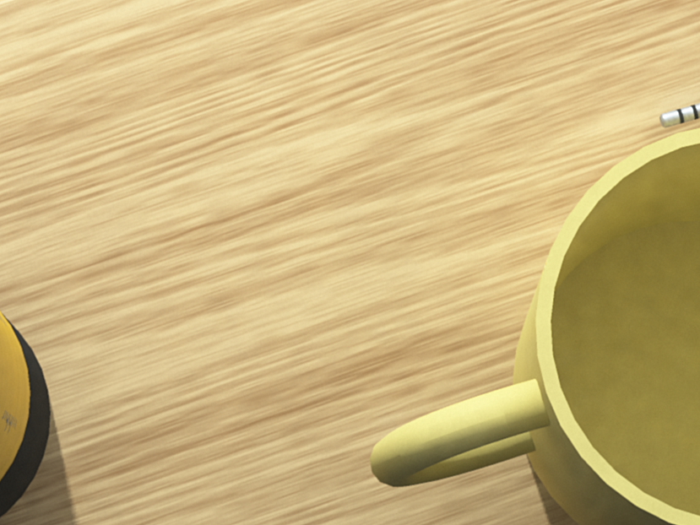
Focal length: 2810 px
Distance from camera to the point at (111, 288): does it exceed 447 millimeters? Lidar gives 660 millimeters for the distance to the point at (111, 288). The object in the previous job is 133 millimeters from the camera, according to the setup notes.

Yes

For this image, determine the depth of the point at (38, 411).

633 millimeters

